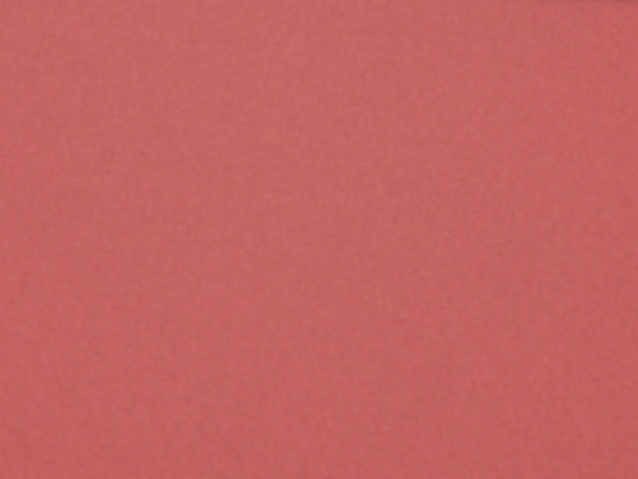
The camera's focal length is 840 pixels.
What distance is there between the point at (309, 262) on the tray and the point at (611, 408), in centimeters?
Close to 7.6cm.

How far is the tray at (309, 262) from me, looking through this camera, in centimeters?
About 17.8cm from the camera.

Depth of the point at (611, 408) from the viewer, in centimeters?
About 18.8cm.

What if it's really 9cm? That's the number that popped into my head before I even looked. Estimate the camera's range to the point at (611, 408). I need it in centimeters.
Maybe 18.8cm.

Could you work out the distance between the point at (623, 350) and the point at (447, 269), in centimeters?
The distance is about 4.4cm.

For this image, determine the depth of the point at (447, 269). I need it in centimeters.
The point at (447, 269) sits about 17.9cm away.

